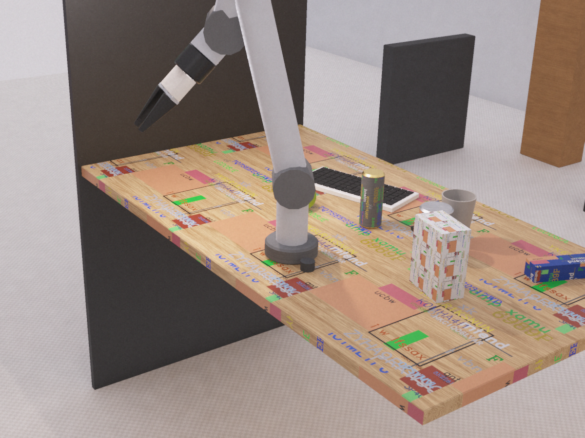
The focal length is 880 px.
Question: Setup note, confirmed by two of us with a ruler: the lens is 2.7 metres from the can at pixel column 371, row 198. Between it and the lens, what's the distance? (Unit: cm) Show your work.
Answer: Depth ≈ 270.0 cm (as stated)
There's nothing to calculate: the depth is 270.0 cm.
